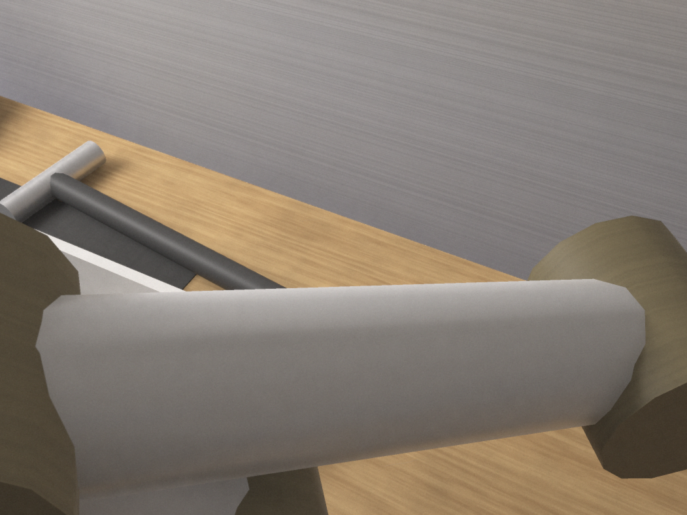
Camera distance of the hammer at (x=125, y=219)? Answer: 68.3 centimetres
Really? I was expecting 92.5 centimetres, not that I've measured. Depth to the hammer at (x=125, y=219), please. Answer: 68.3 centimetres
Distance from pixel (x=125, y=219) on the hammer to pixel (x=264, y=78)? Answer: 45.5 centimetres
